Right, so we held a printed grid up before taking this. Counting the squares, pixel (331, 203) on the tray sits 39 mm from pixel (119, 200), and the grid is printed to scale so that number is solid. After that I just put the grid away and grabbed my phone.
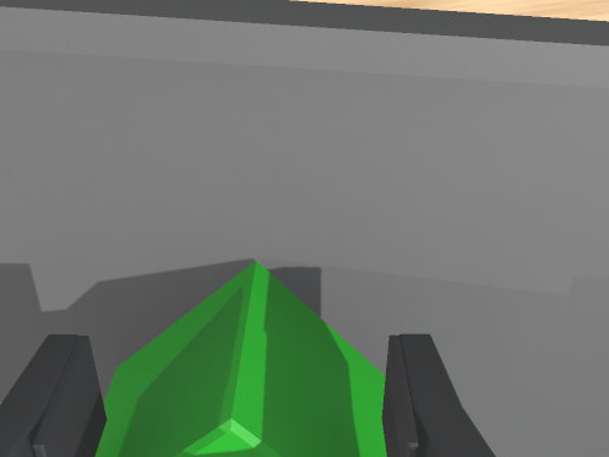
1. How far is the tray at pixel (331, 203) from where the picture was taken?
121 mm.
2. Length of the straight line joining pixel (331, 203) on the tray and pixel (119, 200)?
39 mm.
